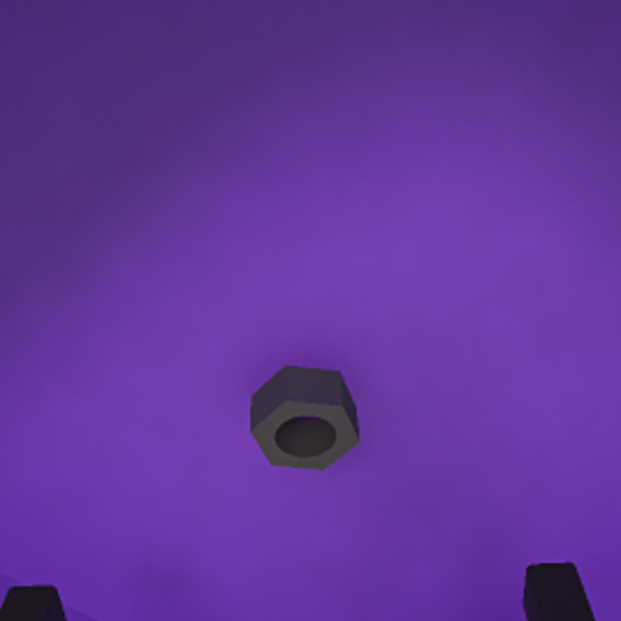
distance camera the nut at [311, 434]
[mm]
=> 171
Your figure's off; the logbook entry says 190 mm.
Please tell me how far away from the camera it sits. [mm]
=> 190
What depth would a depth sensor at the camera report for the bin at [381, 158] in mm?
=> 151
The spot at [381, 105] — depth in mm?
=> 144
